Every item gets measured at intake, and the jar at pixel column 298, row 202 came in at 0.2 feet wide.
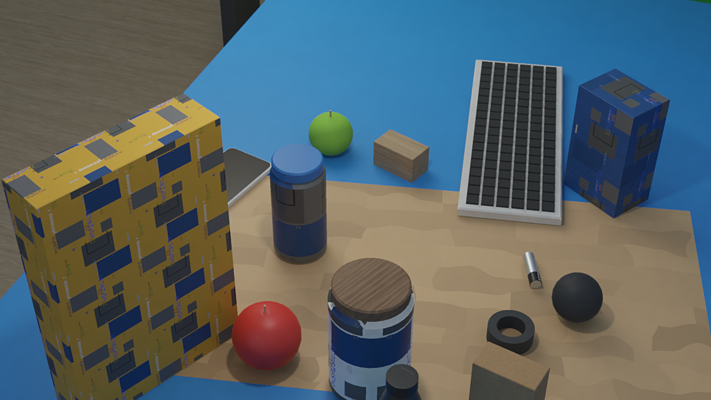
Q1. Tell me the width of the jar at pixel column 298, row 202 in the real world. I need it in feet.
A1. 0.2 feet

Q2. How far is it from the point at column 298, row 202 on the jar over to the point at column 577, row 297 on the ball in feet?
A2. 1 foot

